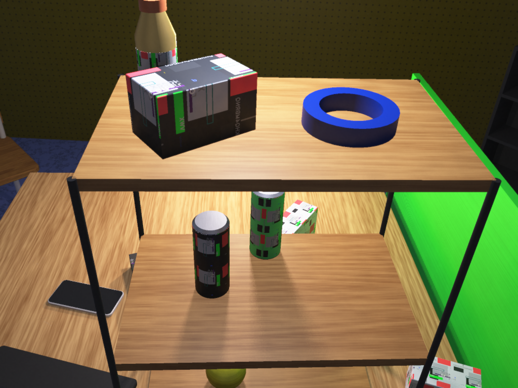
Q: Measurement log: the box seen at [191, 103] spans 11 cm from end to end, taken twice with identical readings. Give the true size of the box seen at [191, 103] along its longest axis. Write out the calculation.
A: Real size = 11.0 cm (your figure)
No estimate is needed, so the answer is 11.0 cm.
